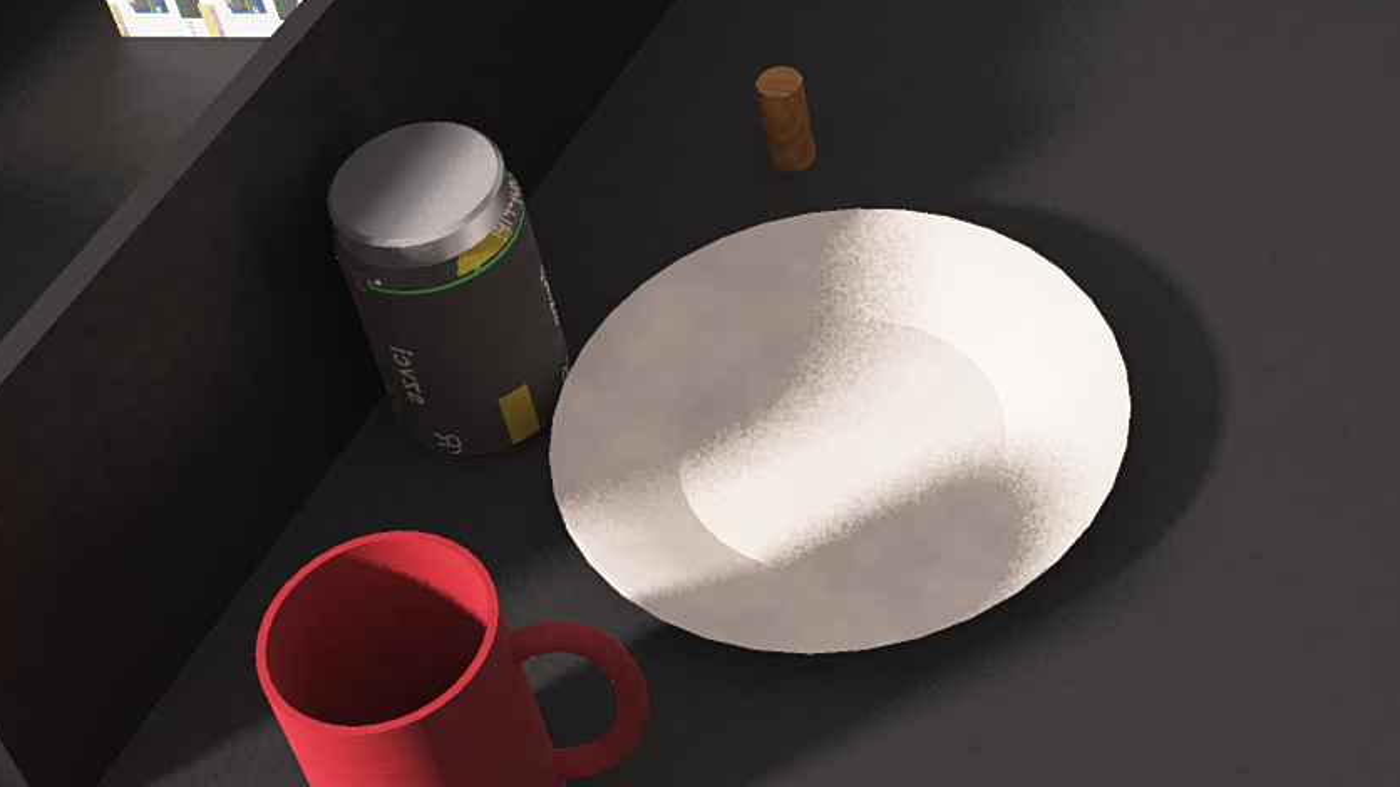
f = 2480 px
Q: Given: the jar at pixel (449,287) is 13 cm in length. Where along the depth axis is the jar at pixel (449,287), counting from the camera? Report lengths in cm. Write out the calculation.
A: Actual span ~ 13.0 cm (your figure)
Edges: (399, 127), (496, 449)
Span in pixels = sqrt((496 - 399)**2 + (449 - 127)**2) = 336 px
Depth = focal length * actual span / span in pixels = 2480 * 13.0 / 336 = 96.0 cm
